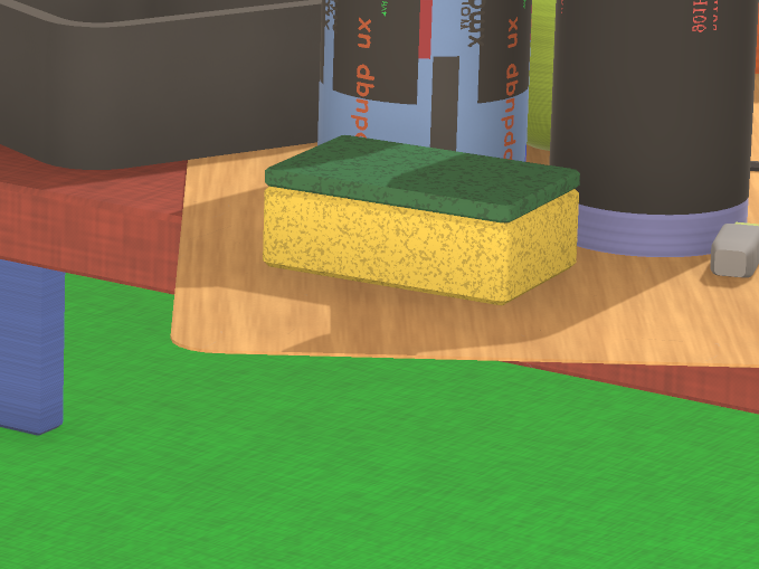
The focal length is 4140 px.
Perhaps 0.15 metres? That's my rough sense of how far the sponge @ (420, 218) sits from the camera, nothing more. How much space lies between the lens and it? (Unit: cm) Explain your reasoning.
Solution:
Physical size ≈ 10.6 cm
Edge pixels: (264, 196), (576, 243)
Size in pixels = √((576 - 264)² + (243 - 196)²) = 316 px
Depth = focal length · physical size / size in pixels = 4140 · 10.6 / 316 = 138.9 cm
